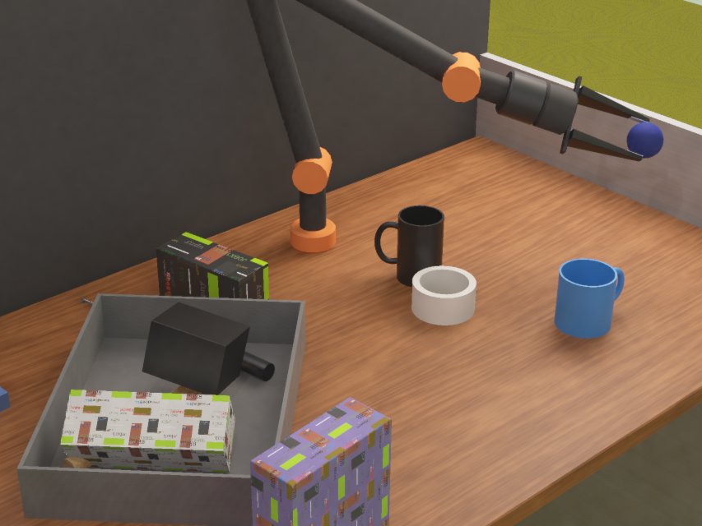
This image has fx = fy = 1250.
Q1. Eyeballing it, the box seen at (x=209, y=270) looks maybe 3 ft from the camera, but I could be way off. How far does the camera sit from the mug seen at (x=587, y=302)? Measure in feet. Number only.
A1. 6

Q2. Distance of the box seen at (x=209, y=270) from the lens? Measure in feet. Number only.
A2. 6.1

